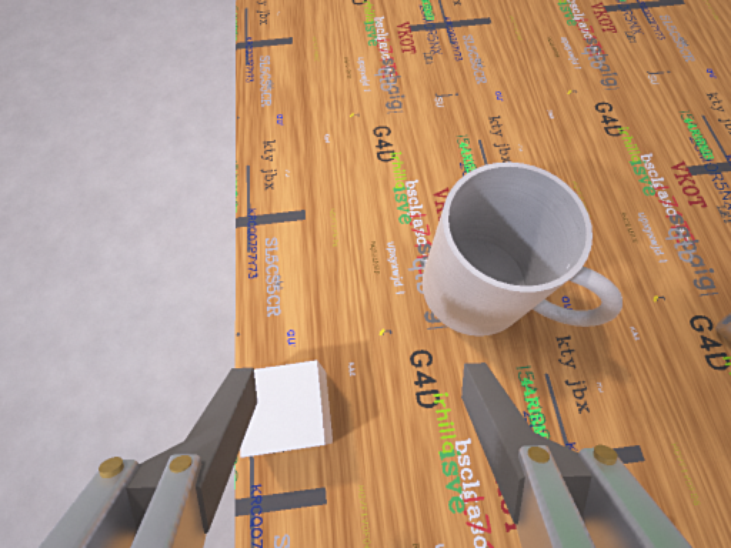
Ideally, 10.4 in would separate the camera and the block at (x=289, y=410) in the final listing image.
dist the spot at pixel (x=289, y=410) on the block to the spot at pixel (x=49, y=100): 58.6 in
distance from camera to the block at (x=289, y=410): 8.7 in
